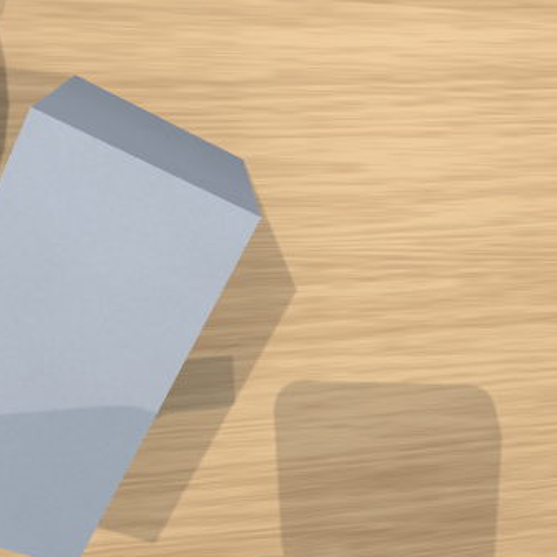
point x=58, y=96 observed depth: 0.11 metres
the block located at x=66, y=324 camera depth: 0.11 metres
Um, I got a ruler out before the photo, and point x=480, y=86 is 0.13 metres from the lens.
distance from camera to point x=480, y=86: 0.13 metres
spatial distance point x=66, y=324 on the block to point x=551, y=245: 0.1 metres
